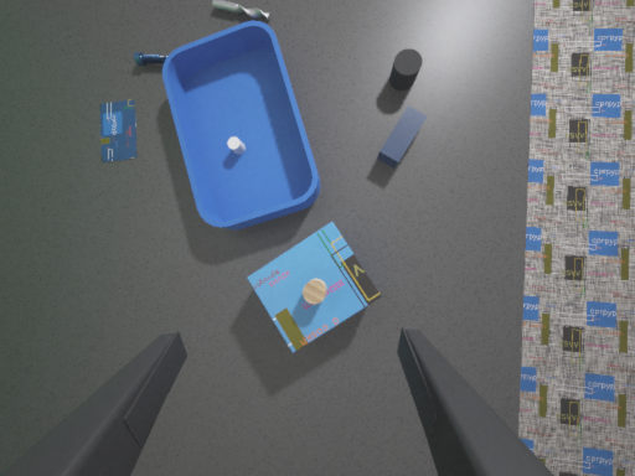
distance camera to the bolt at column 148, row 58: 350 mm
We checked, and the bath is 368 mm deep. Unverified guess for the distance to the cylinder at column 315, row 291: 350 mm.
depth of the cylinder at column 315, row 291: 248 mm
